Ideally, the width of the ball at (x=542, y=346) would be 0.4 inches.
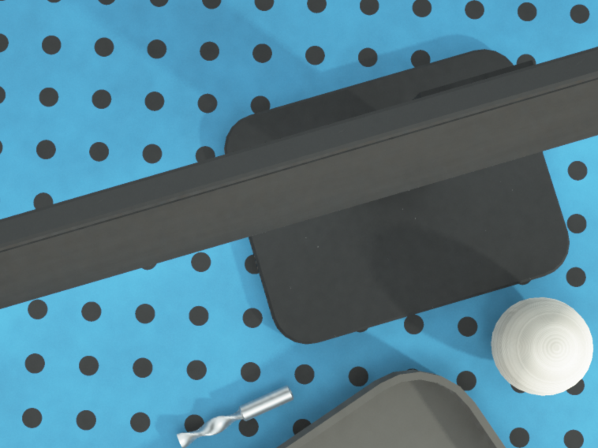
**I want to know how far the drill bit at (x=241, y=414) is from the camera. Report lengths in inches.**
about 30 inches

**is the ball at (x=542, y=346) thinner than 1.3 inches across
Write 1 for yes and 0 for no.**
0

